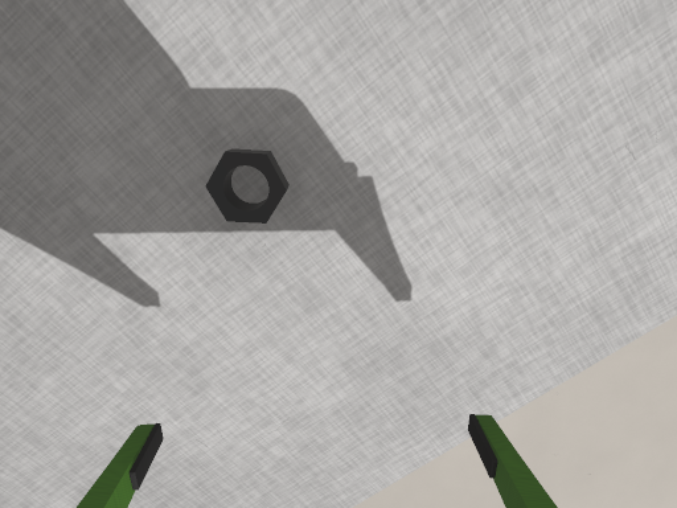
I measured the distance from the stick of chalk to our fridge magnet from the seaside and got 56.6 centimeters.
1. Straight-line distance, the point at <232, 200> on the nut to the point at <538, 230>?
Somewhere around 12.8 centimeters.
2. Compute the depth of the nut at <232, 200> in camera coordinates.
15.1 centimeters from the camera.
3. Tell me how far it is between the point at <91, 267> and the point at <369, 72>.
I'd say 13.8 centimeters.
